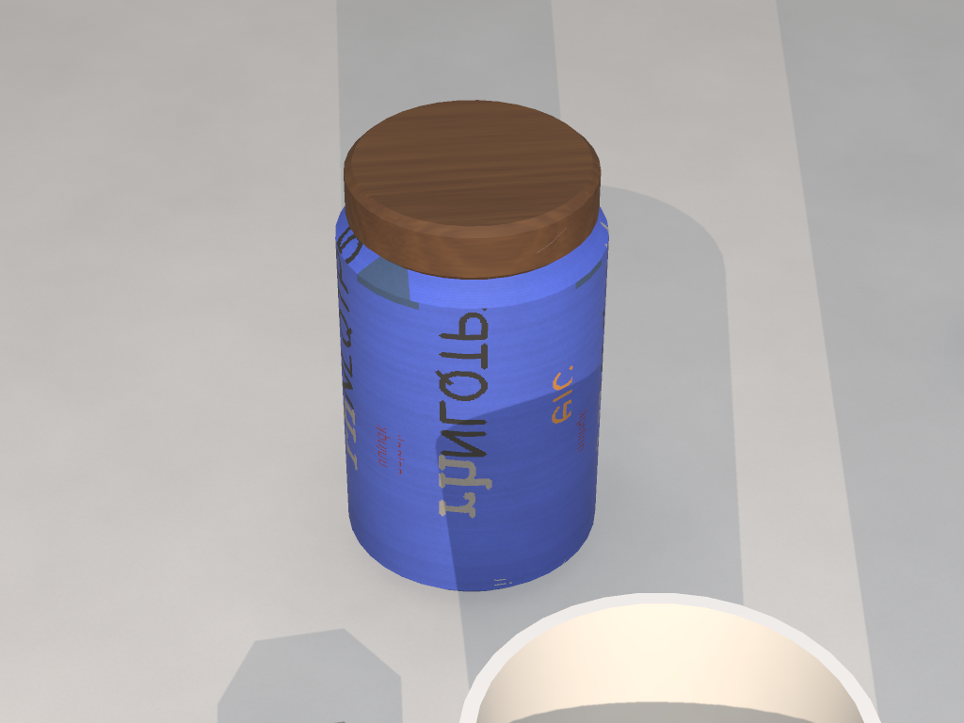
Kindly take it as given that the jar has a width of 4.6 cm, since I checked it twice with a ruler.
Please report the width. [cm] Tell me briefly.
The true width of the jar is 4.6 cm.
